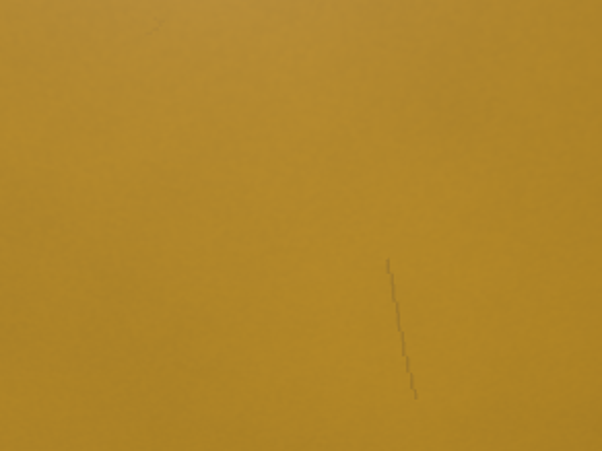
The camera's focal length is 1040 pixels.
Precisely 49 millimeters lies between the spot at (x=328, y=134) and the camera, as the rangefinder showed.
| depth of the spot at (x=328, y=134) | 49 millimeters |
